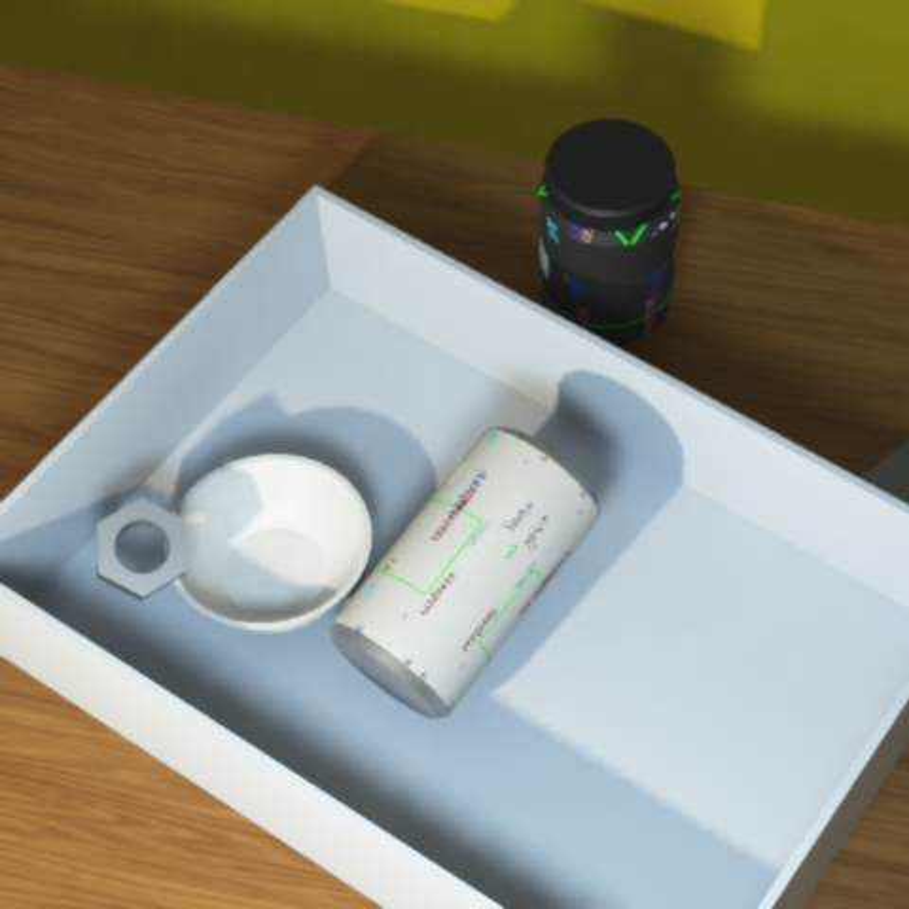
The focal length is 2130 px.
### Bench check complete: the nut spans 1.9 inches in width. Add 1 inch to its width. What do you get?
2.9 inches

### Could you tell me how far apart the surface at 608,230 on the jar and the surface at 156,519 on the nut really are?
roughly 12.6 inches

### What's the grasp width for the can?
roughly 3.2 inches

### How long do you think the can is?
roughly 6.5 inches

